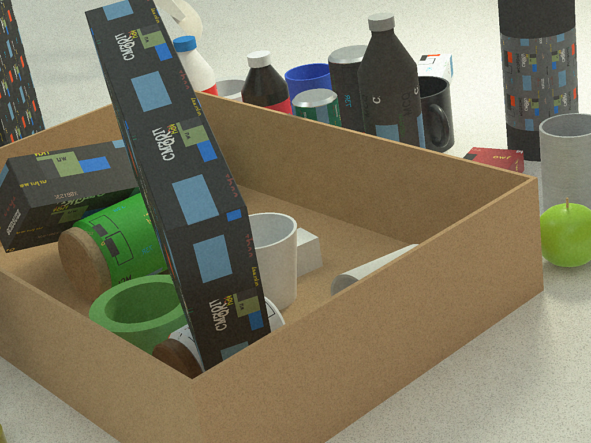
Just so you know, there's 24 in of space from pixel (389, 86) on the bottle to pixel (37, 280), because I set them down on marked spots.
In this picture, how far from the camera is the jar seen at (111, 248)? Roughly 57.3 in.
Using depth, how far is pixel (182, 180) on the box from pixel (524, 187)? Roughly 18.2 in.
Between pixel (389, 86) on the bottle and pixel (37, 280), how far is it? 24 in.
